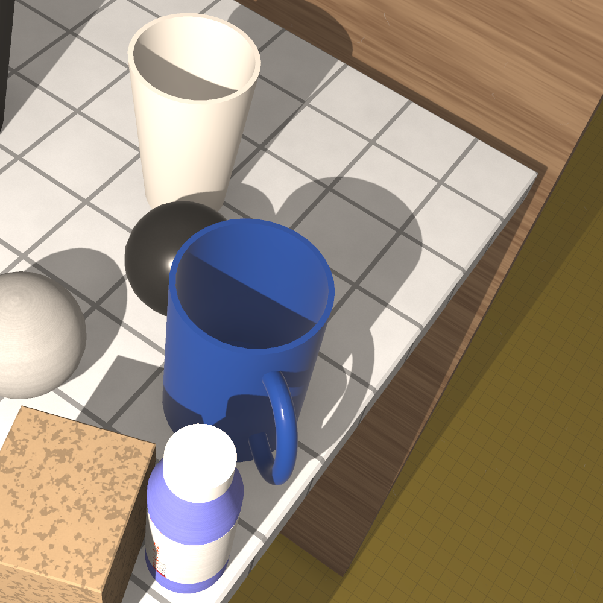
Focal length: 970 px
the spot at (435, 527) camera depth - 151.8 cm
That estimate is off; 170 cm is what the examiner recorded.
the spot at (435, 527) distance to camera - 170 cm
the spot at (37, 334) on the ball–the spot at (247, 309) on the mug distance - 12.8 cm
